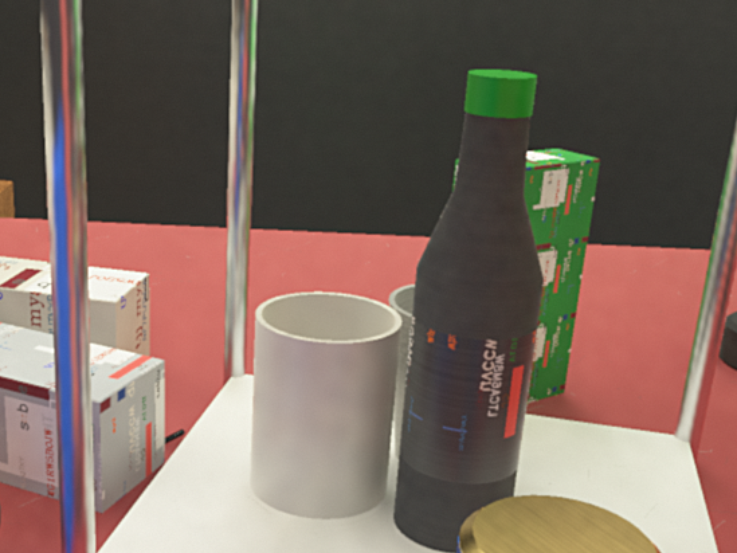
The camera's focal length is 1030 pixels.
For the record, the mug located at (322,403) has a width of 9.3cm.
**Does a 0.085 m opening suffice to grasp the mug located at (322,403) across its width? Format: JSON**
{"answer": false}

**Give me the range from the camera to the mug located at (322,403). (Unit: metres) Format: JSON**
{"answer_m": 0.653}

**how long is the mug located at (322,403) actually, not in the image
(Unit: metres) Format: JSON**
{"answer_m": 0.158}

